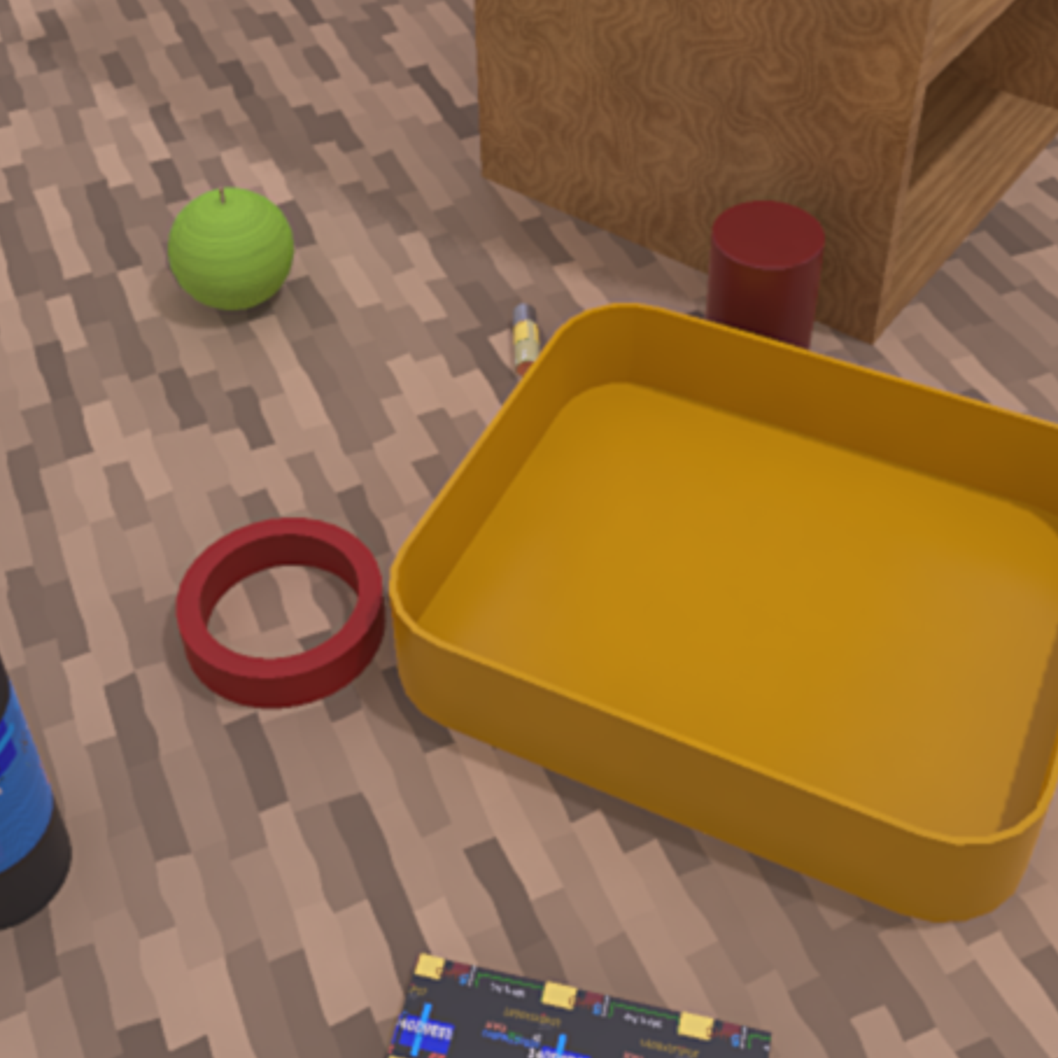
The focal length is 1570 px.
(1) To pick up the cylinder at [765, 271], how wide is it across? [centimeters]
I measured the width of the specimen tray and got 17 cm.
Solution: 6
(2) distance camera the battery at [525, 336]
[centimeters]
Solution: 90.5
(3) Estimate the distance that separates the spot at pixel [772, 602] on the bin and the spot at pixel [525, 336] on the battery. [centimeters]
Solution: 22.3
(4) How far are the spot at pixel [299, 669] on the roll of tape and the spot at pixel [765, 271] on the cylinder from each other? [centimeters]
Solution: 31.6
